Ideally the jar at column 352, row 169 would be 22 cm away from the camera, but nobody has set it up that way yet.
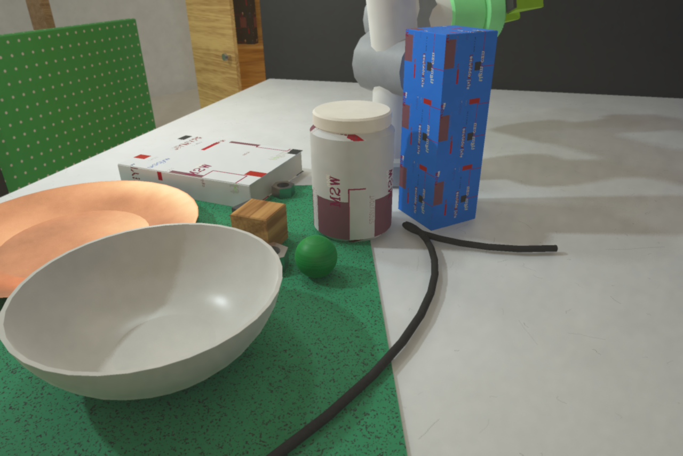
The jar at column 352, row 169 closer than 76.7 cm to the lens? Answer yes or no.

yes

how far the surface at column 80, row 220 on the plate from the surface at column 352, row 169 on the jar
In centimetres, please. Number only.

32.8

